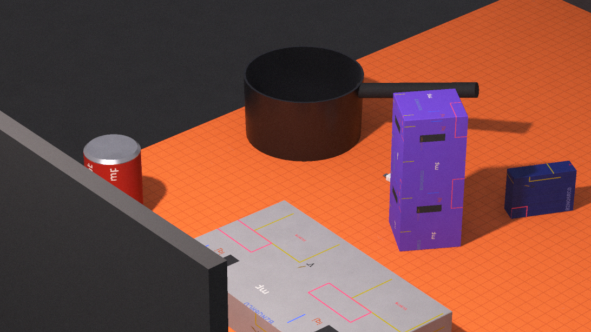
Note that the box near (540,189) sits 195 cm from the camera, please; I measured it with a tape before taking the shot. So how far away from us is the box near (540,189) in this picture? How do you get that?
Depth = 195.0 cm (your figure)
Answer: 195.0 cm
